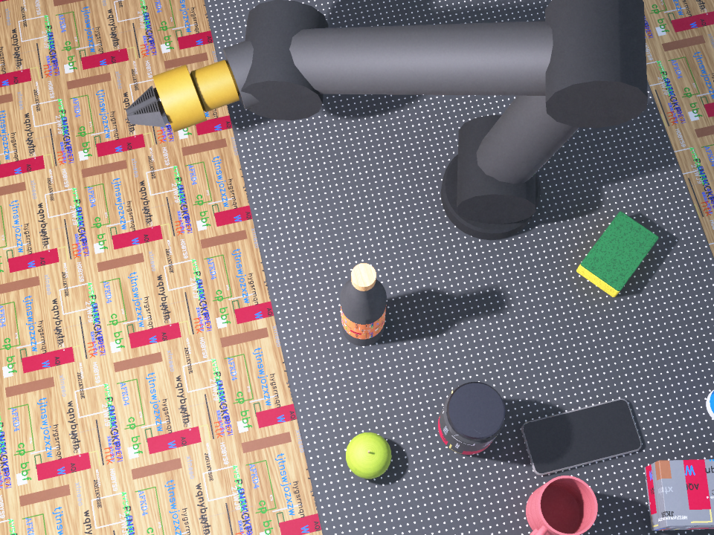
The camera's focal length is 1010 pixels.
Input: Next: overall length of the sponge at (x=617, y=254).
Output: 11cm
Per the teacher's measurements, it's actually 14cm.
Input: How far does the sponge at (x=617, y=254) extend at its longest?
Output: 14cm
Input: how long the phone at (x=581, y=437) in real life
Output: 20cm
